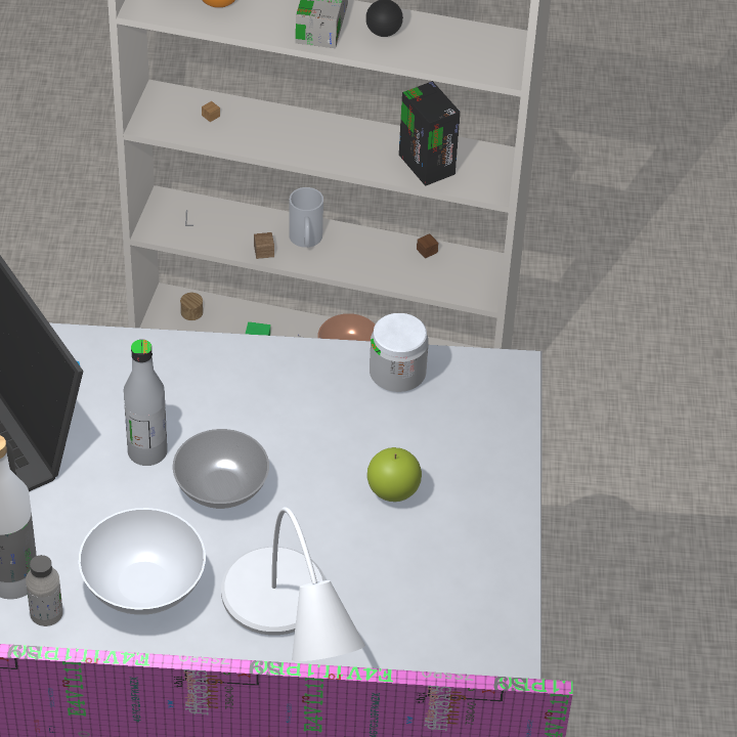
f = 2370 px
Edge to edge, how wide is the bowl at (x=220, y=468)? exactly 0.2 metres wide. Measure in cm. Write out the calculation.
Physical size: about 20.0 cm (as stated)
No estimate is needed, so the answer is 20.0 cm.
